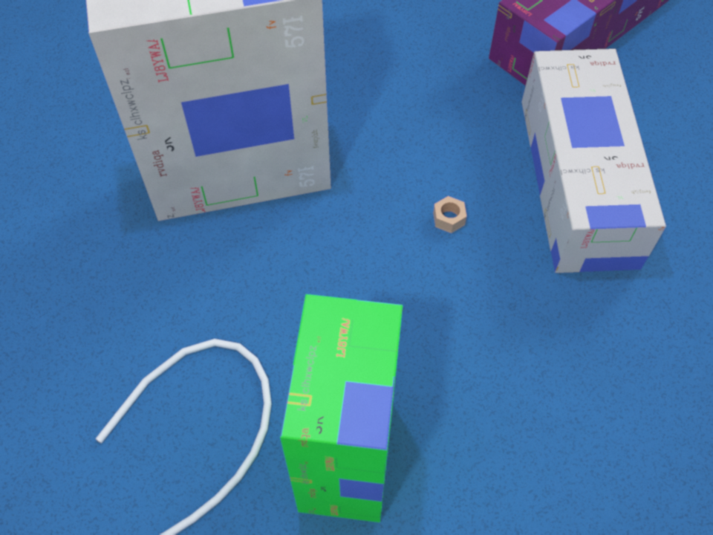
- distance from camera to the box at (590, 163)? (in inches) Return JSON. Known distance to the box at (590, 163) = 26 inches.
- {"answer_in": 26}
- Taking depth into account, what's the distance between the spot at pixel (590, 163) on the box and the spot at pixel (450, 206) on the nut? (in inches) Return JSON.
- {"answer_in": 4.8}
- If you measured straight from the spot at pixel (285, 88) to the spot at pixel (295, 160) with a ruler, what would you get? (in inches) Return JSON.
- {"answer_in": 3.4}
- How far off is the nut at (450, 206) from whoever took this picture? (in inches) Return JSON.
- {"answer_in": 28}
